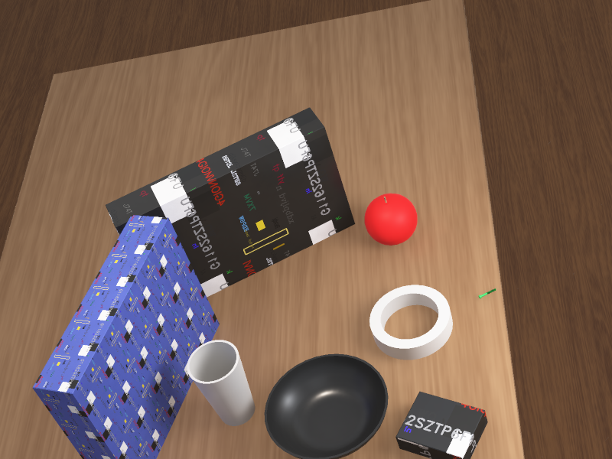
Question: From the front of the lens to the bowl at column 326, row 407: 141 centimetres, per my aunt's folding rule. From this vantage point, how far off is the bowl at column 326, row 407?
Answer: 141 centimetres.

